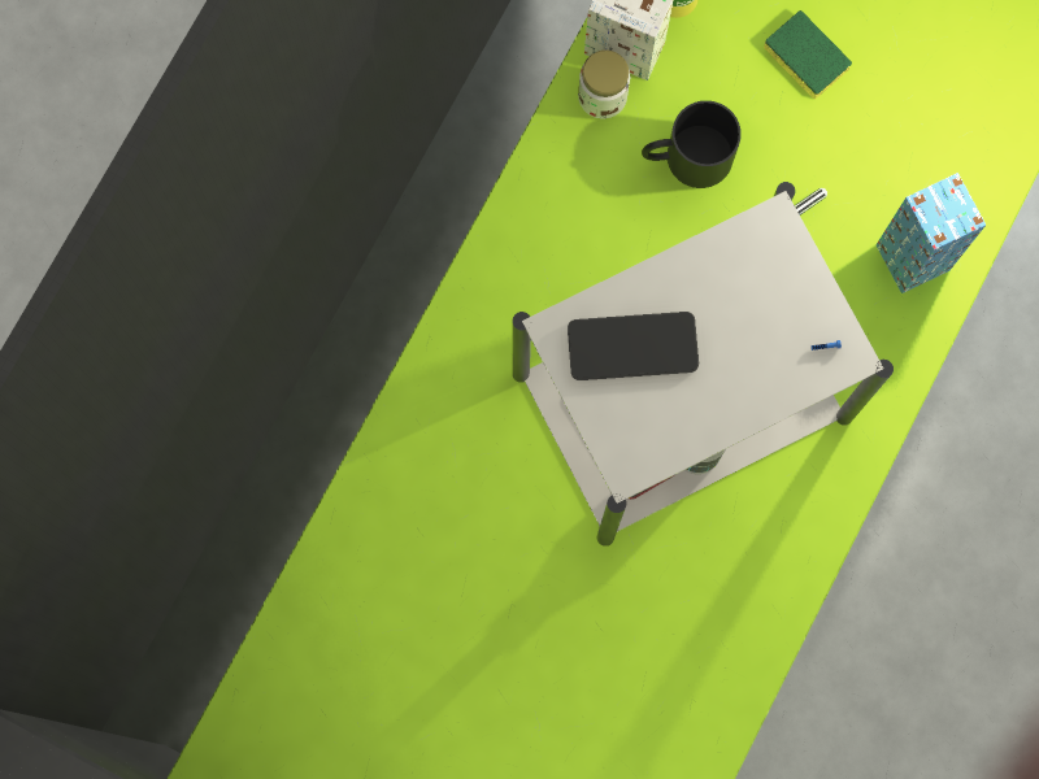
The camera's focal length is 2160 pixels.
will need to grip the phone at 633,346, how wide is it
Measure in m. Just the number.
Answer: 0.07
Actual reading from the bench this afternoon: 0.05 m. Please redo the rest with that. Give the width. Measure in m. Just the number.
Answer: 0.05
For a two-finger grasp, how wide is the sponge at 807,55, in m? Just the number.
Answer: 0.05
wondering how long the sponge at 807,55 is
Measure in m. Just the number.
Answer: 0.07
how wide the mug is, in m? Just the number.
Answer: 0.08
